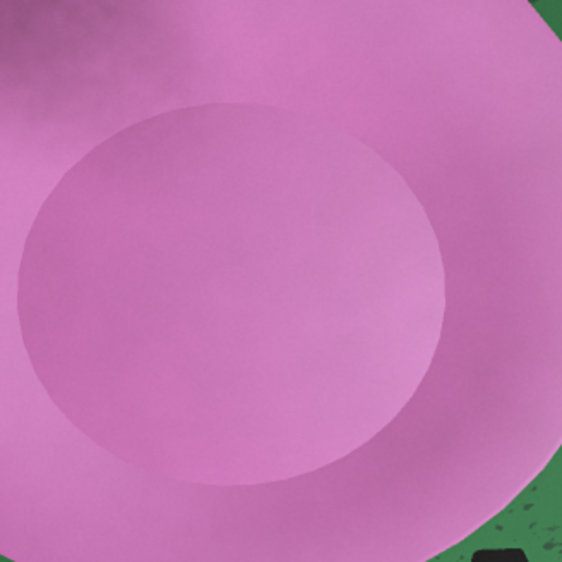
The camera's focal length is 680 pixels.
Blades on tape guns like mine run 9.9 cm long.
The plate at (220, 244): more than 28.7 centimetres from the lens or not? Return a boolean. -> False
